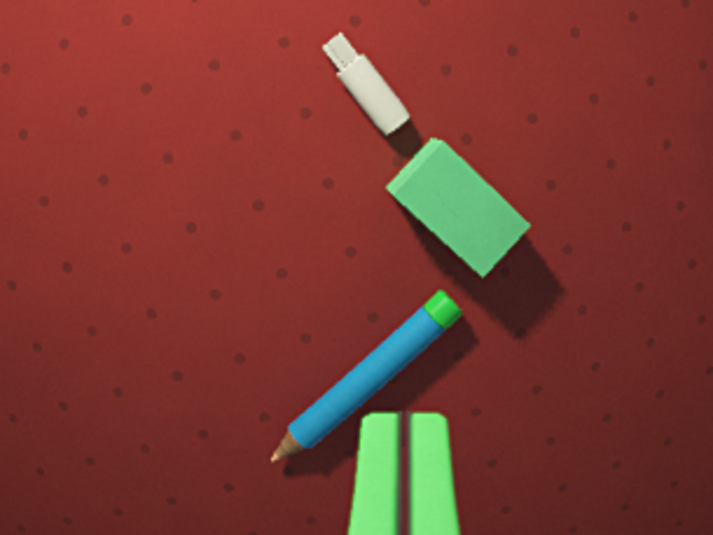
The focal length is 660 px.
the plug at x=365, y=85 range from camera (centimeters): 30.9
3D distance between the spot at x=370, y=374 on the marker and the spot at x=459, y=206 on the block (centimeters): 10
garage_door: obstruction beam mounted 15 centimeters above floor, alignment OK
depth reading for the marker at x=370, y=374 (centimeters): 34.1
